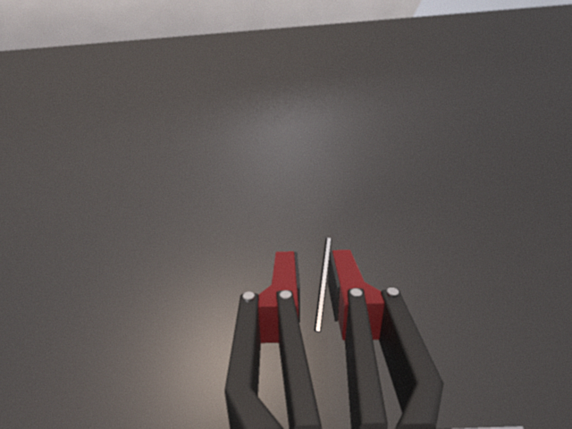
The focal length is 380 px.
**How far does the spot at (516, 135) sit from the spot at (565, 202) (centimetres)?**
approx. 6.3cm

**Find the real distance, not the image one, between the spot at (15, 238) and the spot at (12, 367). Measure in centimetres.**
approx. 6.7cm

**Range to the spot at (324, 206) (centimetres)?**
approx. 24.4cm

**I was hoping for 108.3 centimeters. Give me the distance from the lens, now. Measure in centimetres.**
approx. 24.4cm

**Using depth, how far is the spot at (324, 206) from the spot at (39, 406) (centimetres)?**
approx. 18.1cm

